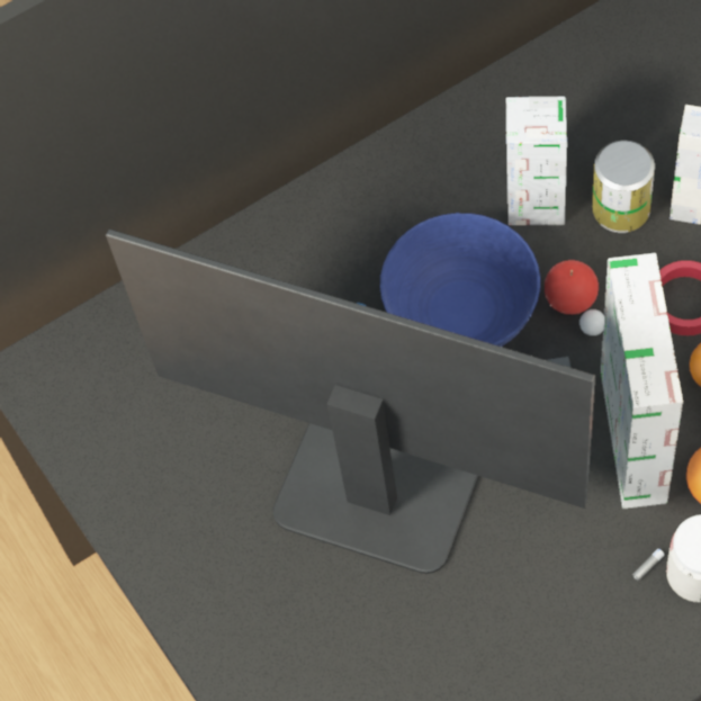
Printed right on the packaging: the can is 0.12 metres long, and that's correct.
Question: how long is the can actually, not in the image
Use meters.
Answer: 0.12 metres

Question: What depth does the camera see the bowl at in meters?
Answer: approx. 2.54 metres

